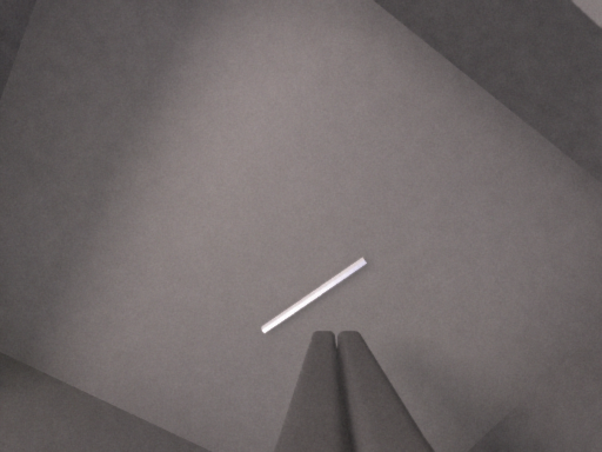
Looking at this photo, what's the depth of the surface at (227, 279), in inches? 5.1 inches
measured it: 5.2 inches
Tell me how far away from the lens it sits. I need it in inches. 5.2 inches
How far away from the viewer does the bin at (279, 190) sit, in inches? 4.8 inches
